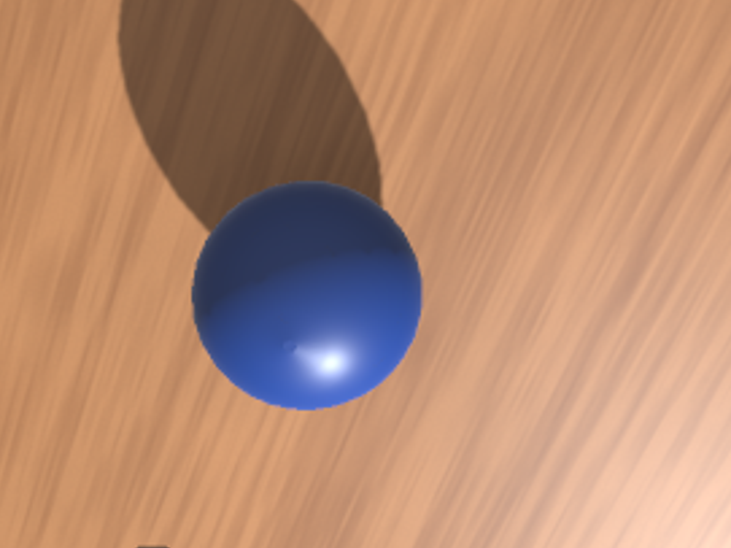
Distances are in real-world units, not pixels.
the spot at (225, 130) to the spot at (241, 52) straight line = 0.016 meters.
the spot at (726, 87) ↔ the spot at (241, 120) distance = 0.095 meters.
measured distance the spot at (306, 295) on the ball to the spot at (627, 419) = 0.089 meters.
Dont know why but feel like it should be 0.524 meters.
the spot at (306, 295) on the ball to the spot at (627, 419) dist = 0.089 meters.
